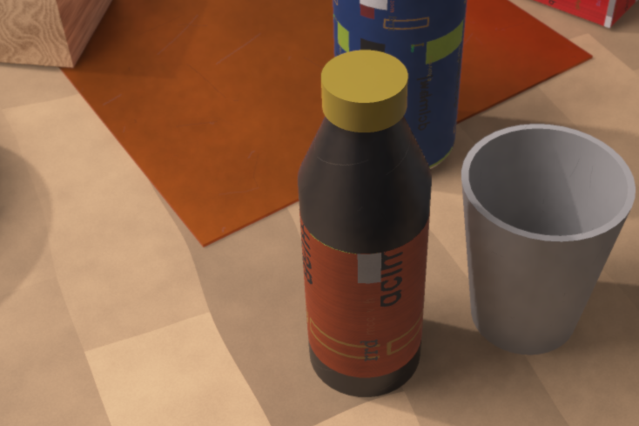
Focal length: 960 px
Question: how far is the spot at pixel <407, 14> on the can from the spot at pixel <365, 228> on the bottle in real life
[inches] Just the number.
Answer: 5

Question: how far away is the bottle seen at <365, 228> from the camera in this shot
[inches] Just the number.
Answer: 14

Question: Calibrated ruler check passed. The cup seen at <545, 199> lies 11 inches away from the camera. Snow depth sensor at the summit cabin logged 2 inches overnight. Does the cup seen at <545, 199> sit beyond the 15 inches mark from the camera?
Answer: No

